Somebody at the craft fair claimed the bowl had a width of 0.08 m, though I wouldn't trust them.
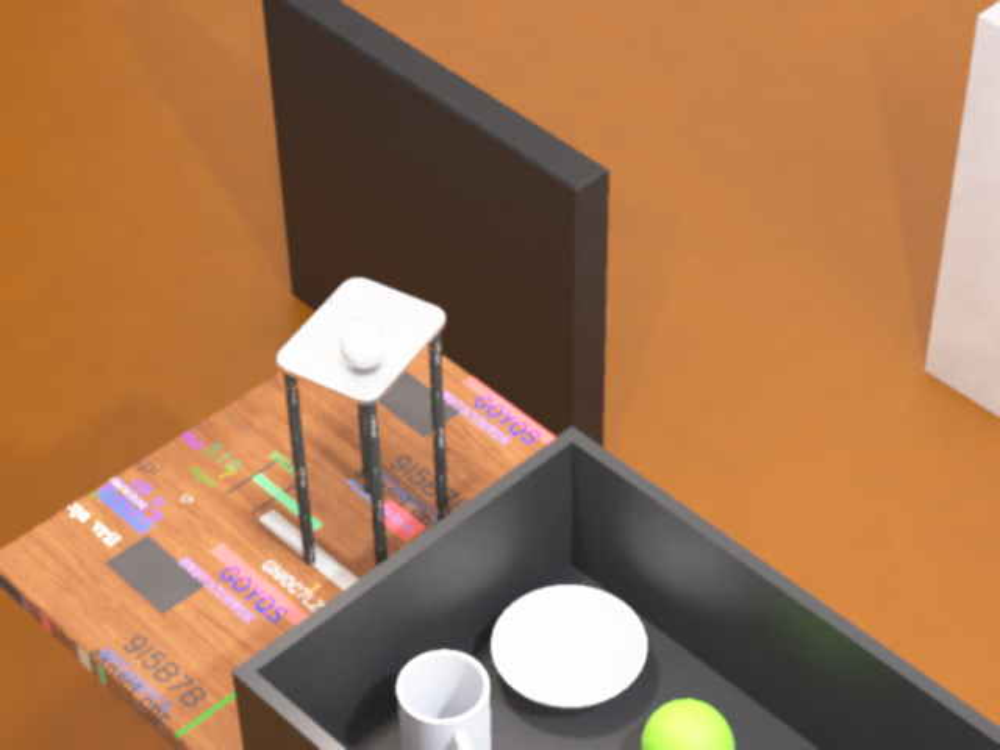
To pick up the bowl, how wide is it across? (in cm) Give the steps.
Depth ≈ 214.9 cm
Endpoints: (492, 647), (646, 647)
Apparent span = 646 - 492 = 154 px
Focal length ≈ 2380 px
Actual span = depth · apparent span / focal length = 214.9 · 154 / 2380 = 13.9 cm
